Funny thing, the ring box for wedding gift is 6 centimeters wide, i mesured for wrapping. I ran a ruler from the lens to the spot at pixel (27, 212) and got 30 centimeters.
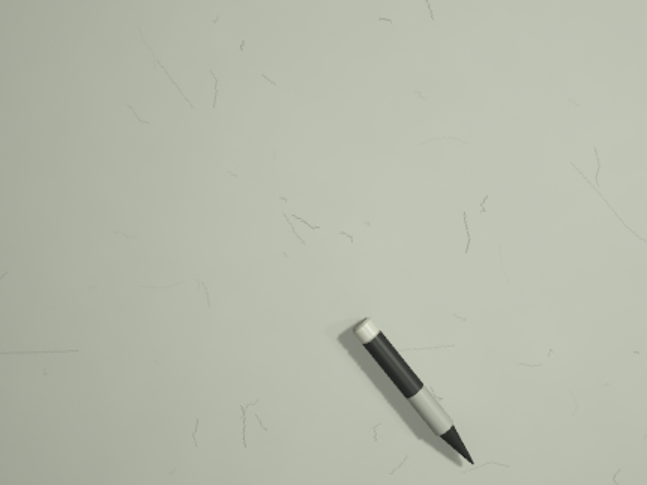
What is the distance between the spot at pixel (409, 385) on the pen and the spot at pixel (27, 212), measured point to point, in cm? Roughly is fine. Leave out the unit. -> 17
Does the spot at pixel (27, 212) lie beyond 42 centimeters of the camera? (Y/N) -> N
